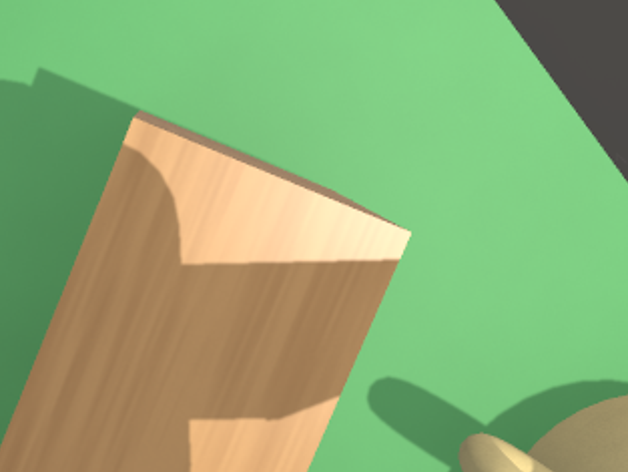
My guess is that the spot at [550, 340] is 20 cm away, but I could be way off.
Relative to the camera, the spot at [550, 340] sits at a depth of 25 cm.
